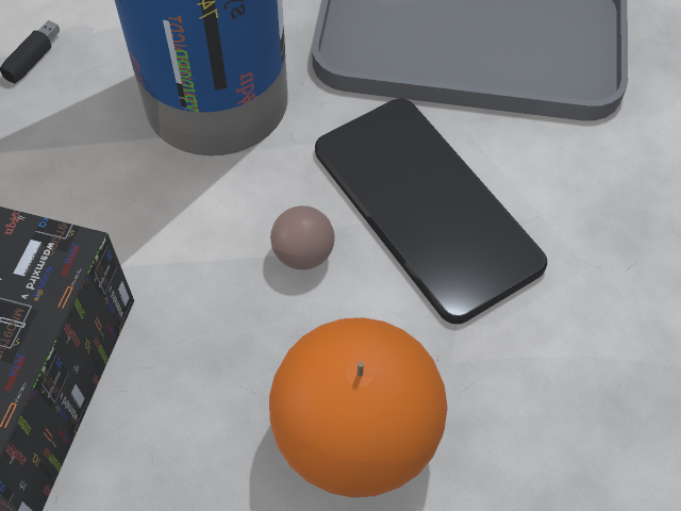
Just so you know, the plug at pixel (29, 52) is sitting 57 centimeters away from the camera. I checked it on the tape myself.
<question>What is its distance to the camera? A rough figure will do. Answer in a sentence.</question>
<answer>In camera coordinates, the plug at pixel (29, 52) has a depth of 57 centimeters.</answer>
